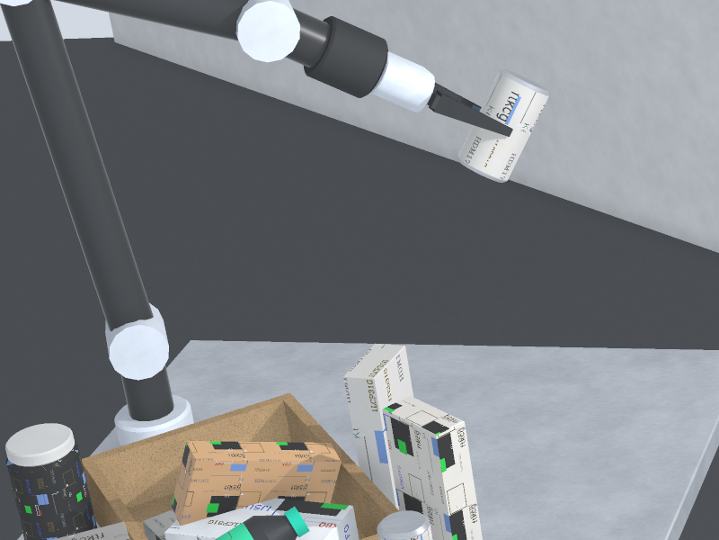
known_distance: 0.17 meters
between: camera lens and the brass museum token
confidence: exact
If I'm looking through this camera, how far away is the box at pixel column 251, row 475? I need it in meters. Approx. 2.57 meters.
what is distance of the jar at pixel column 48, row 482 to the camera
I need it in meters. Approx. 2.61 meters.
